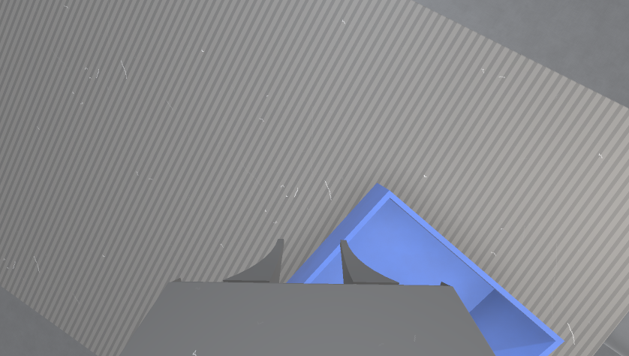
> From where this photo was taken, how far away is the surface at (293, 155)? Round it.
30 centimetres
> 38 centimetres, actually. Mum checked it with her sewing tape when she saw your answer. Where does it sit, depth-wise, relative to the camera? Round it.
38 centimetres
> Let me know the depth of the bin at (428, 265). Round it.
36 centimetres
